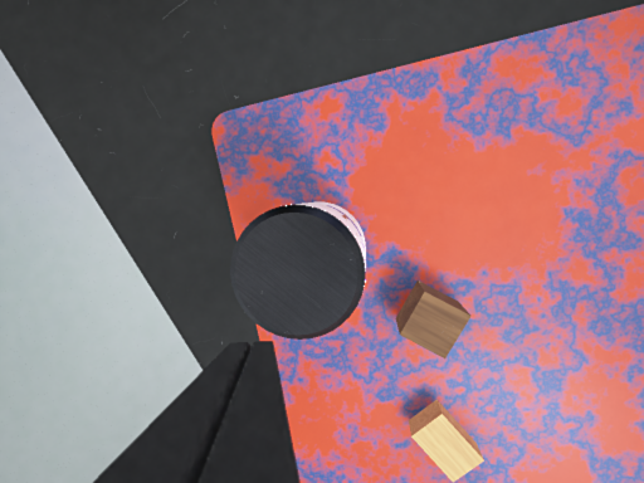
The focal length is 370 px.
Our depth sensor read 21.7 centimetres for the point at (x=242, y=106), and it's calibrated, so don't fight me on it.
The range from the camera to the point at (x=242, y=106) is 21.7 centimetres.
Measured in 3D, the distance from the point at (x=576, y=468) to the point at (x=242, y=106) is 29.2 centimetres.
